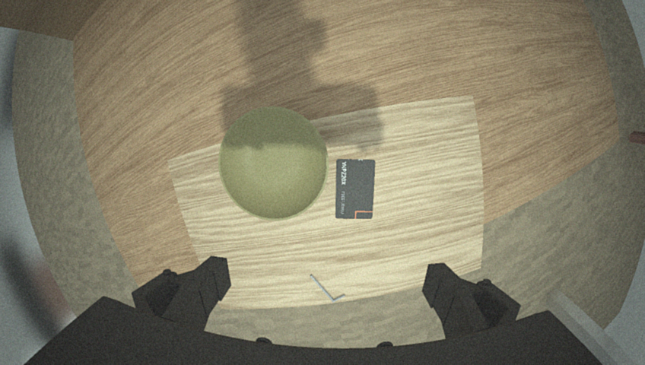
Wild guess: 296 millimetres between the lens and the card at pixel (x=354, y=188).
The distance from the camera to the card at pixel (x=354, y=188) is 331 millimetres.
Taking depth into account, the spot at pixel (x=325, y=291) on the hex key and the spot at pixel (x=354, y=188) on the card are 178 millimetres apart.
